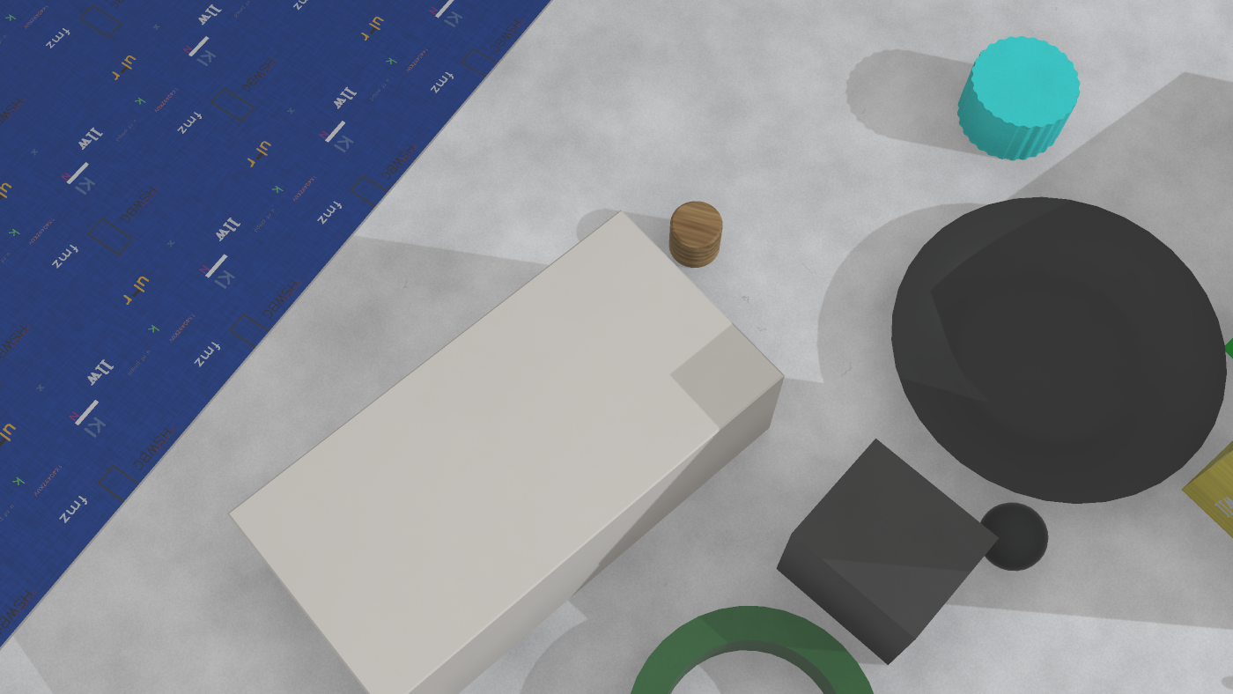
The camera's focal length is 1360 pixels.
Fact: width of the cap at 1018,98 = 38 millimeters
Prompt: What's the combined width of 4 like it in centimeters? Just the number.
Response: 15.2

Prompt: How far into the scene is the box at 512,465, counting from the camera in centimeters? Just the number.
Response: 41.1

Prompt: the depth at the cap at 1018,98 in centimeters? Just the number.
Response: 49.2

